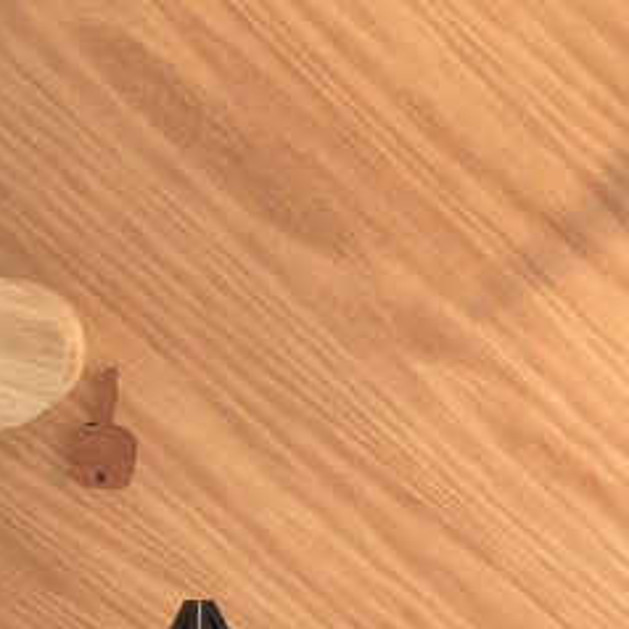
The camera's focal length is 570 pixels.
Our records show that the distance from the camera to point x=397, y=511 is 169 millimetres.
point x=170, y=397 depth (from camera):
156 millimetres
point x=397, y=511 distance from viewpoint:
169 millimetres
